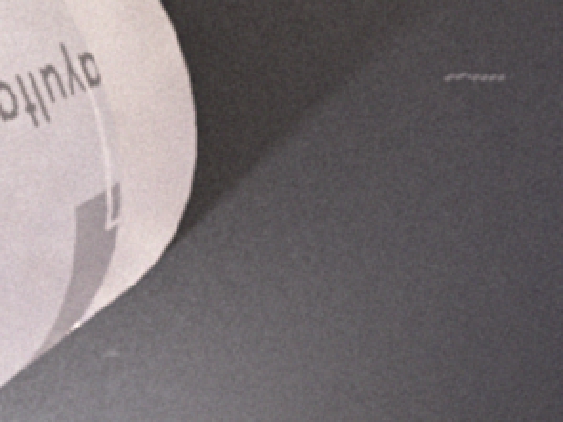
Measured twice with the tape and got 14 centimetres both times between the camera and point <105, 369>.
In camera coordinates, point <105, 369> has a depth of 14 centimetres.
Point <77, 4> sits 10.7 centimetres from the camera.
